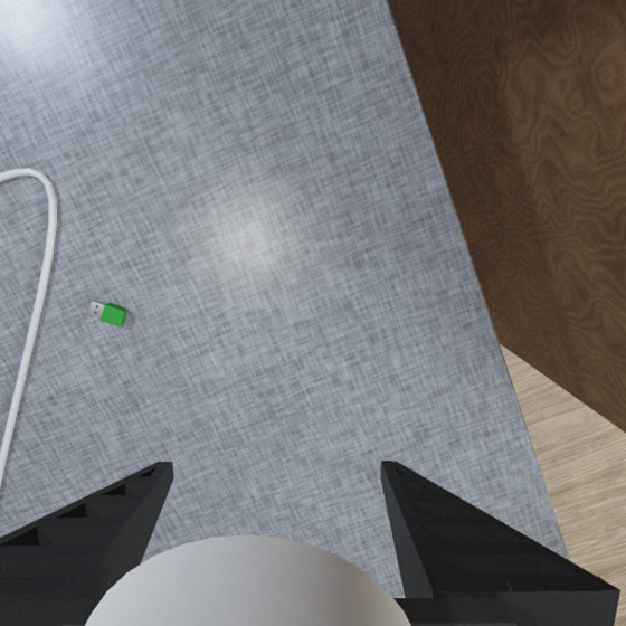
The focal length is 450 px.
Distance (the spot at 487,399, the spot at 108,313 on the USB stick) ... 0.343 metres
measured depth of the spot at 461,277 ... 0.383 metres
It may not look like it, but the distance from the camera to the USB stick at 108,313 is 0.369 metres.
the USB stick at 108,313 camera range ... 0.369 metres
